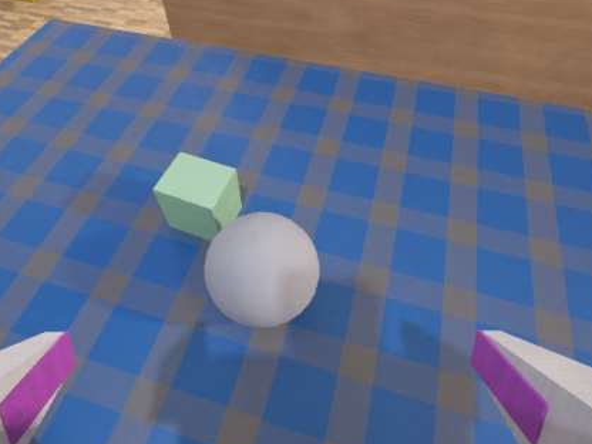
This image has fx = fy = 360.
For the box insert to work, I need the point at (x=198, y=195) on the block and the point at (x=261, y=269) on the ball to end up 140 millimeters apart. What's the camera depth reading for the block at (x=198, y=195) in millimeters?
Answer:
roughly 223 millimeters
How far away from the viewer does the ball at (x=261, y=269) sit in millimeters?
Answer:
roughly 176 millimeters
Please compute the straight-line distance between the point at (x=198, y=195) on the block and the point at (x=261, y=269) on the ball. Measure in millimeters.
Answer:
roughly 76 millimeters
